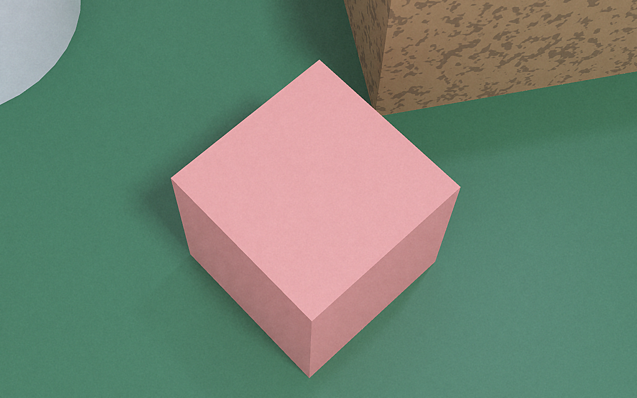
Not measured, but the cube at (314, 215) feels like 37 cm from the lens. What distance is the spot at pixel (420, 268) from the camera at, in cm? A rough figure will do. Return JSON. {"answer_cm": 28}
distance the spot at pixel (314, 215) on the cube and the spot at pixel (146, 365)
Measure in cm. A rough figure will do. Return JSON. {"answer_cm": 7}
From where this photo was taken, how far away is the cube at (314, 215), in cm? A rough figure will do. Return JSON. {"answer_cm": 24}
